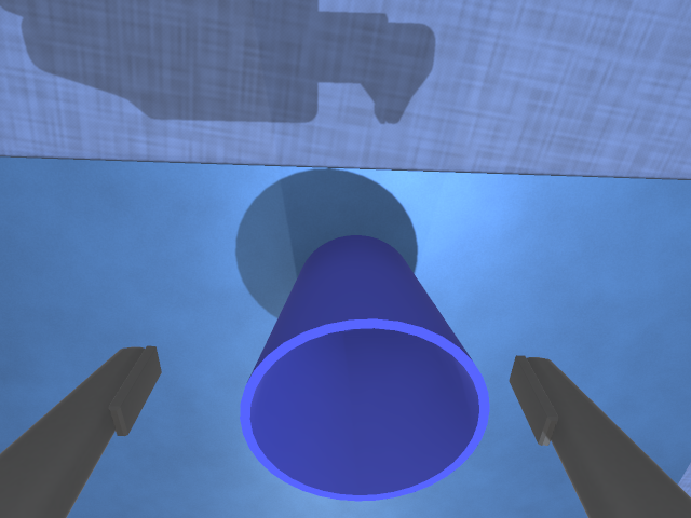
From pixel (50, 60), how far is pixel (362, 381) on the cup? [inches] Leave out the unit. 6.7
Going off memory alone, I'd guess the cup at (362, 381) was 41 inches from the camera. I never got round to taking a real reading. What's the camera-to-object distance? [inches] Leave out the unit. 7.2
